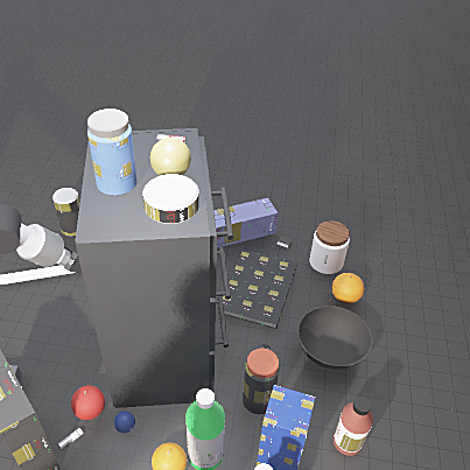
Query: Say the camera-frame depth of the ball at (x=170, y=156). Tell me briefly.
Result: I'd estimate 86.4 centimeters.
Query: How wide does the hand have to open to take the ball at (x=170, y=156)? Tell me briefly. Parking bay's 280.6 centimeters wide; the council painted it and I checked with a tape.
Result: 6.3 centimeters
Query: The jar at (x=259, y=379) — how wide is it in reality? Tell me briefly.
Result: 6.2 centimeters, roughly.
